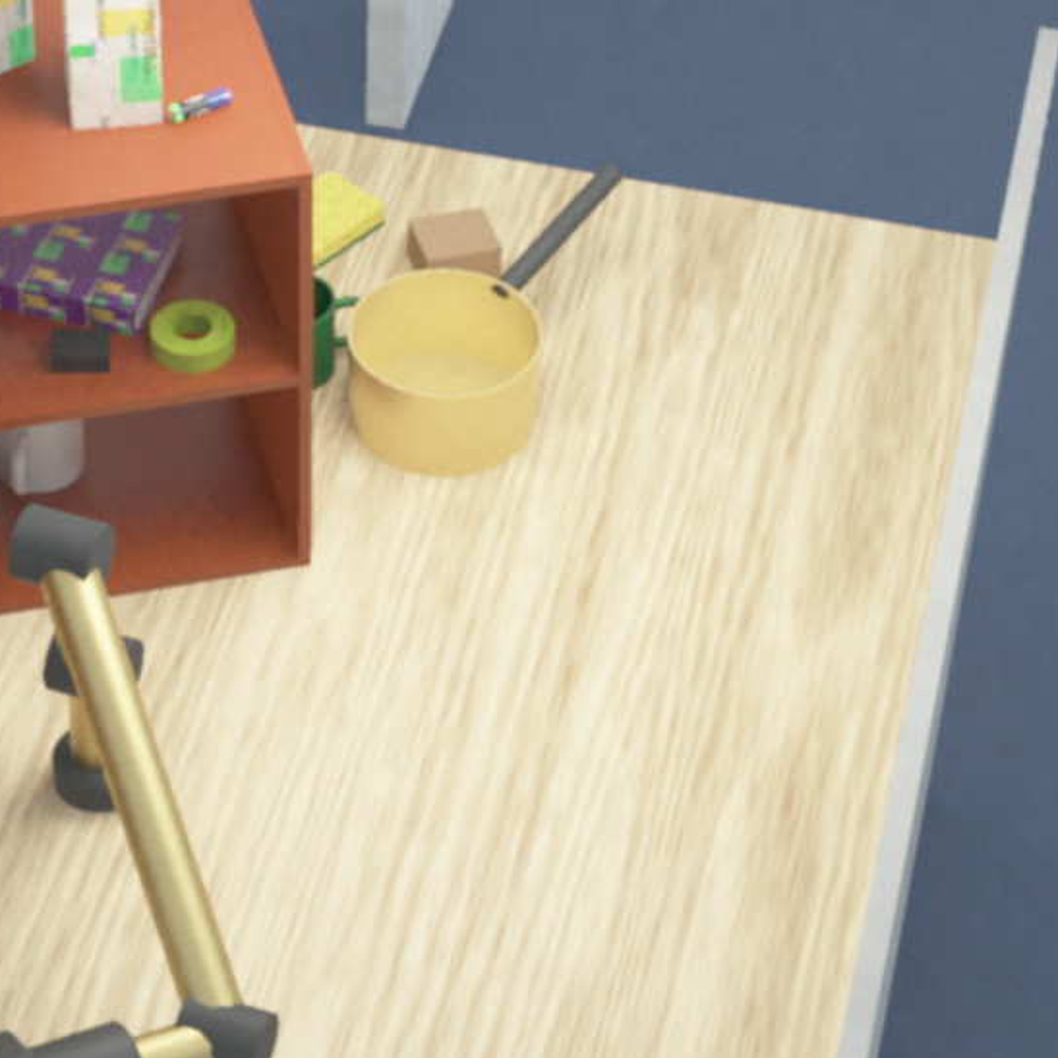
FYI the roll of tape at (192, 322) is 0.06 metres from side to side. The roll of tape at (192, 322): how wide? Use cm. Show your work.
True size = 6.0 cm (as stated)
No estimate is needed, so the answer is 6.0 cm.
